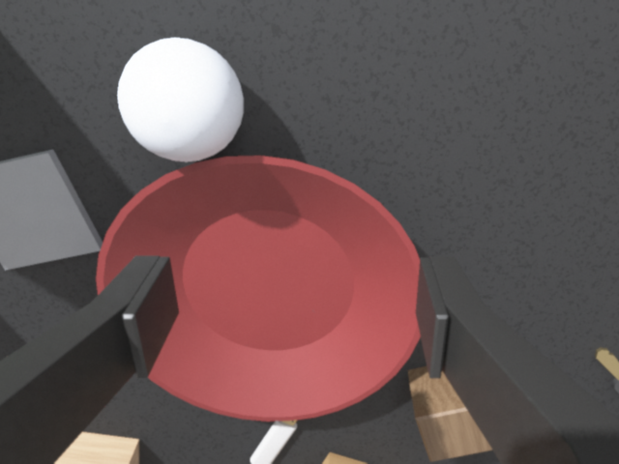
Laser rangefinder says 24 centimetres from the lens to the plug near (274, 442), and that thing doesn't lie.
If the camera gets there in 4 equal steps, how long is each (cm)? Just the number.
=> 6
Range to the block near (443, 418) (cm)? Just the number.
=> 19.4
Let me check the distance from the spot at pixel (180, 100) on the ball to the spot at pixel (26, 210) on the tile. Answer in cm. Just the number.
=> 8.9
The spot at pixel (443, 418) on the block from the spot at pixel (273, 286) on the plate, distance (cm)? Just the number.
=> 8.3
